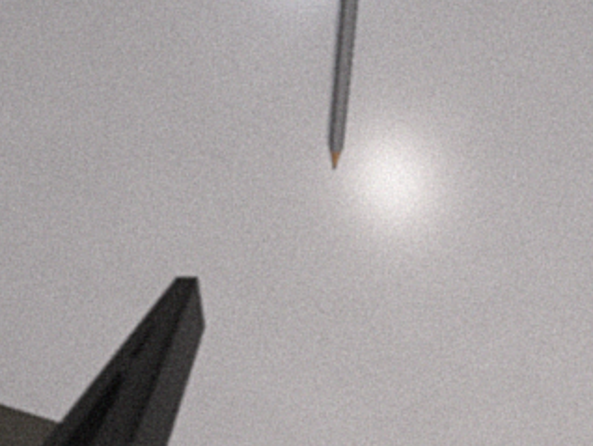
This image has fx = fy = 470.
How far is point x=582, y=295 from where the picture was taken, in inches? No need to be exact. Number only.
13
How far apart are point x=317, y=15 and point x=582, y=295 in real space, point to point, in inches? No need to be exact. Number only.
11
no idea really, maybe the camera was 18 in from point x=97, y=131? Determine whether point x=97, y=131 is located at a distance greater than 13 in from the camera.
no
